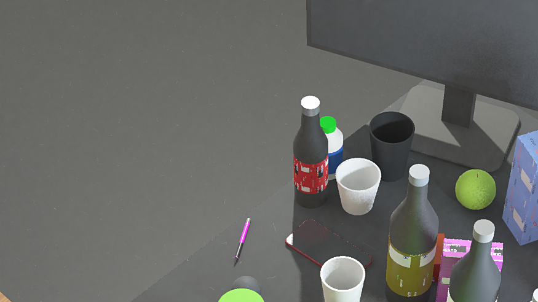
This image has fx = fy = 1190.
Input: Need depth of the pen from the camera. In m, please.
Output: 2.05 m.
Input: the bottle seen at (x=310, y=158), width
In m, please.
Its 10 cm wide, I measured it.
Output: 0.1 m.
